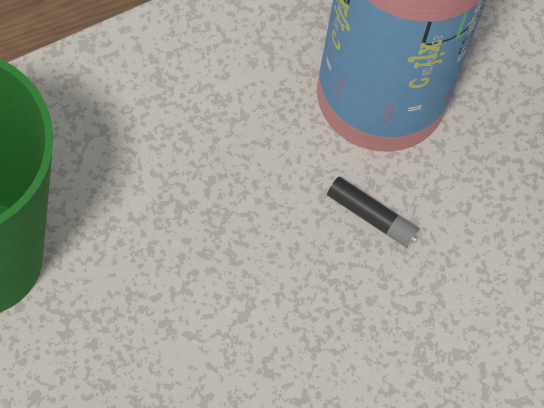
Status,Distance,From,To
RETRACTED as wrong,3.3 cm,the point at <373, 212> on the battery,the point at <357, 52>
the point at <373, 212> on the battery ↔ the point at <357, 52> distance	8 cm
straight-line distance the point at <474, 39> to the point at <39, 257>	23.8 cm
